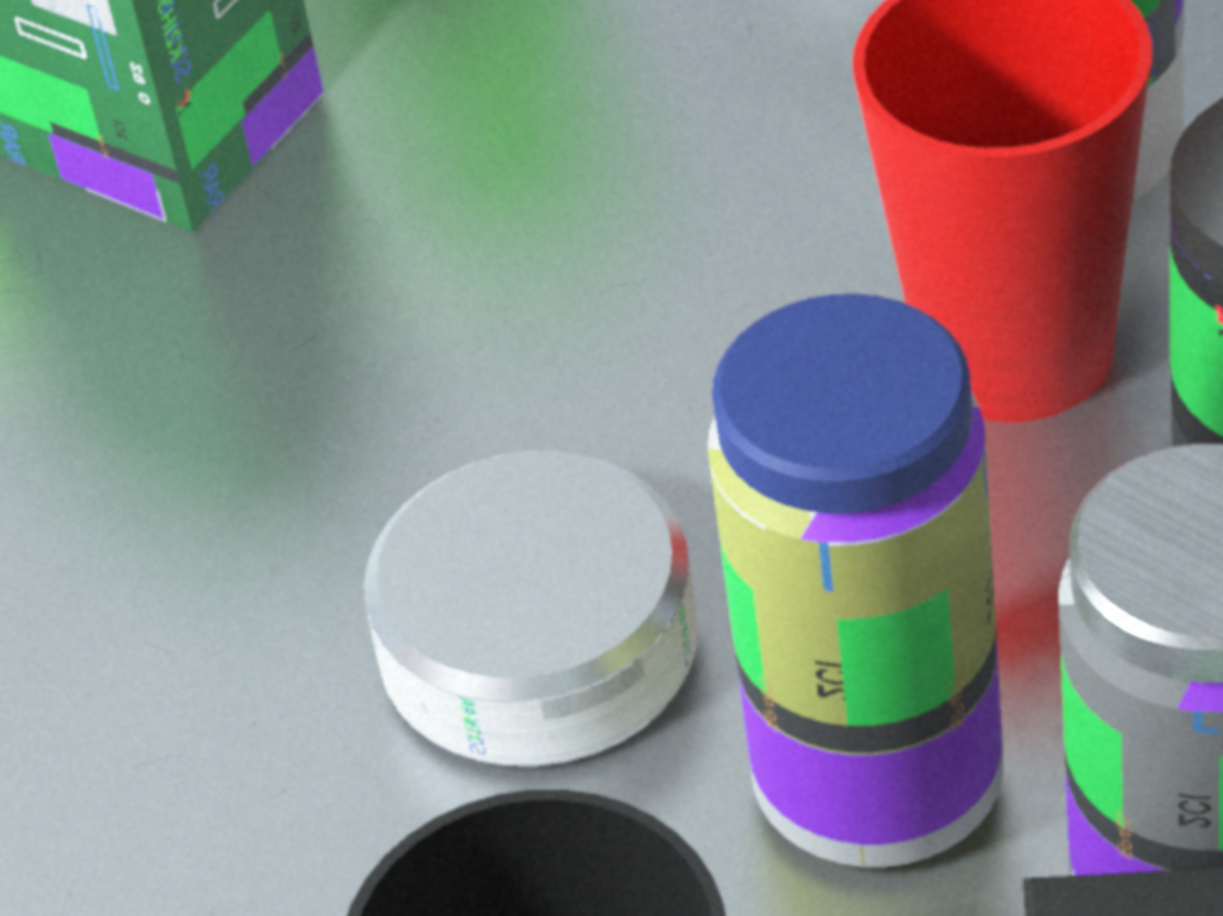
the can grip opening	8.3 cm
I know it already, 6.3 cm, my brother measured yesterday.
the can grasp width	6.3 cm
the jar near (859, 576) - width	4.7 cm
